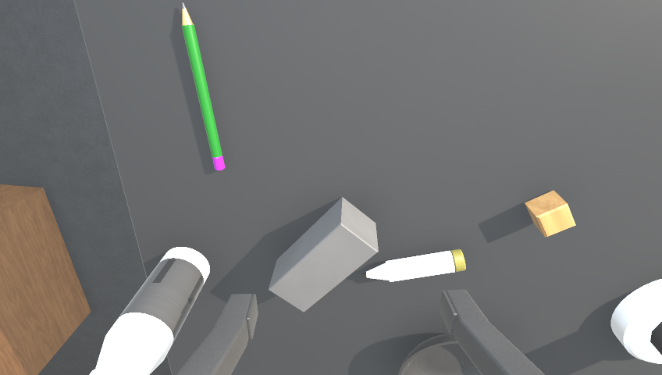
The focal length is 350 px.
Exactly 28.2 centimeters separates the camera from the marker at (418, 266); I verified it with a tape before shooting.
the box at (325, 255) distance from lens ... 25.4 centimeters
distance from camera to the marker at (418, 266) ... 28.2 centimeters
